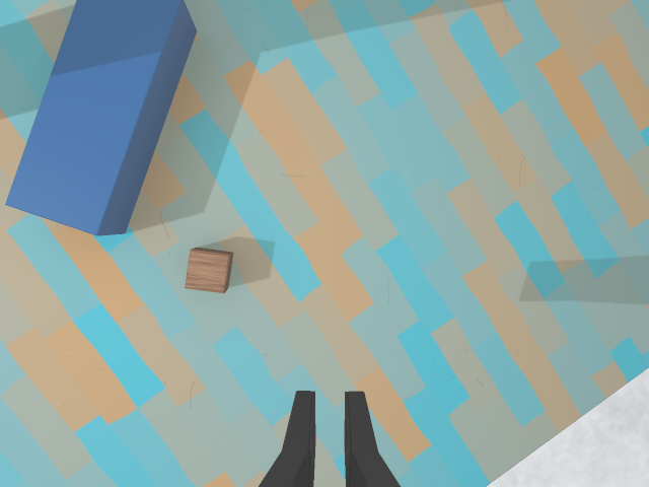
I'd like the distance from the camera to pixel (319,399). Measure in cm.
26.4 cm
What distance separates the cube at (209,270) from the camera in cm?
23.2 cm
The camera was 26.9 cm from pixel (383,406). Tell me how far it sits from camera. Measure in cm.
26.9 cm
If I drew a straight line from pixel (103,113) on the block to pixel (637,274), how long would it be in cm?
32.9 cm
